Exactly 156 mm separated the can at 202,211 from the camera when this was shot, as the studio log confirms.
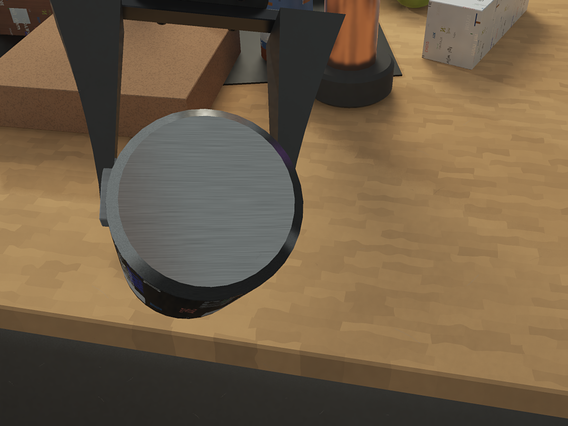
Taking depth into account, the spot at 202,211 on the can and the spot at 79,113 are 357 mm apart.
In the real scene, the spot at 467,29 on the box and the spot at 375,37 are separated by 99 mm, point to point.
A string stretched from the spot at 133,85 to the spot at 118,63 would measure 280 mm.
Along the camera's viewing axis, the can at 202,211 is 156 mm out.
